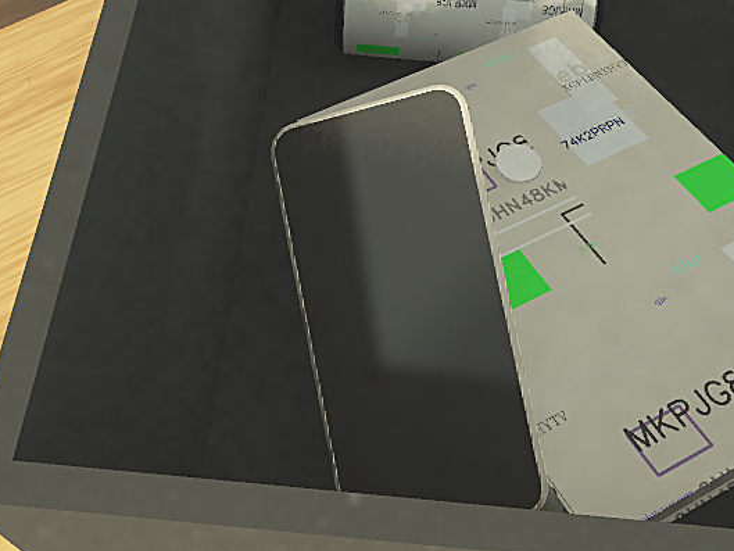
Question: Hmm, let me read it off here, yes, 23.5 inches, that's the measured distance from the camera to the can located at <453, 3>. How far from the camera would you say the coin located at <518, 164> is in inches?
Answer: 19.3 inches.

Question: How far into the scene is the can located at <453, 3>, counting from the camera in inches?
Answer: 23.5 inches.

